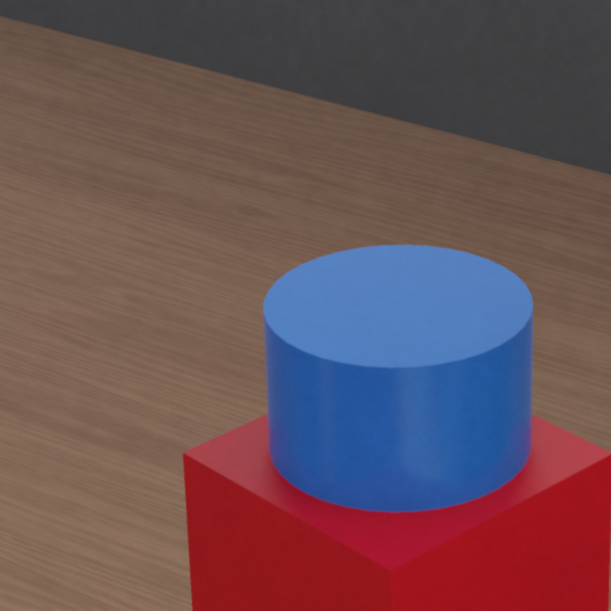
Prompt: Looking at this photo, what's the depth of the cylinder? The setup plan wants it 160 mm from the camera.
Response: about 370 mm

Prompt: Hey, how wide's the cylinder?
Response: about 40 mm

